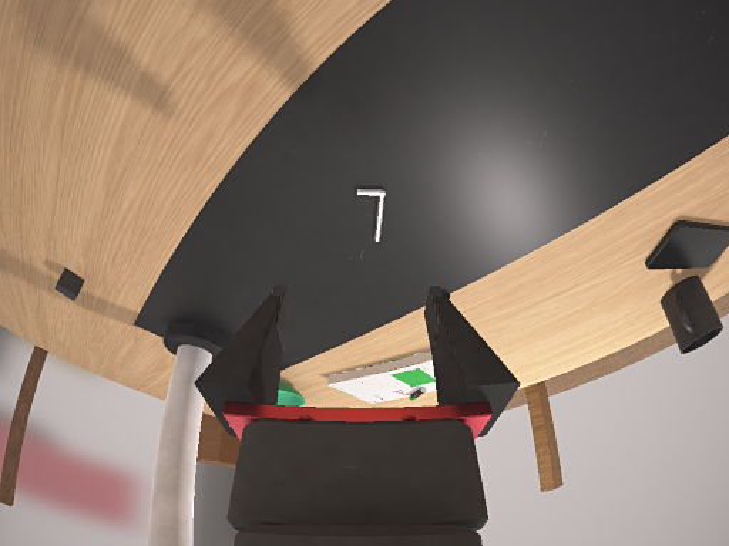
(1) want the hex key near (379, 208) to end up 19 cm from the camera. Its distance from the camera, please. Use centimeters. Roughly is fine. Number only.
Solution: 22
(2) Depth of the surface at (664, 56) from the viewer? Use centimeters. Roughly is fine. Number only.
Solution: 11
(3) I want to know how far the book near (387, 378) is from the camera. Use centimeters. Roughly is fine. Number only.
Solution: 45
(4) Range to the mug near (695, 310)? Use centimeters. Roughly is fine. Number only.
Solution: 28
